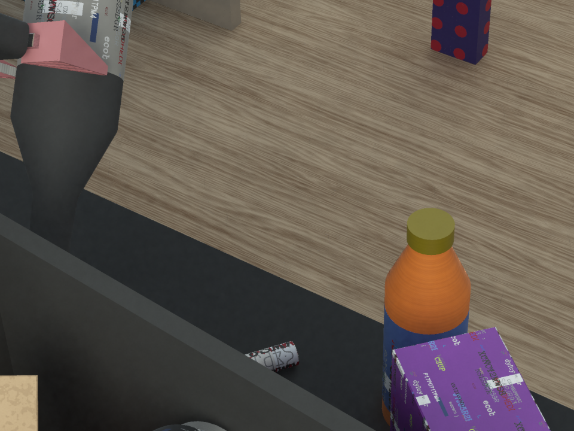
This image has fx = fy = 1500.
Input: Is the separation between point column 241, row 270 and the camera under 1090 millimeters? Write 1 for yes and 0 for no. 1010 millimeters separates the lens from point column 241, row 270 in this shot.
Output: 1.
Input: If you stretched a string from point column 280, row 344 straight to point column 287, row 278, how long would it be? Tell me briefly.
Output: I get 1080 millimeters.
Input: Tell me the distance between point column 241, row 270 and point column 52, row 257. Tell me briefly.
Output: Straight line: 277 millimeters.
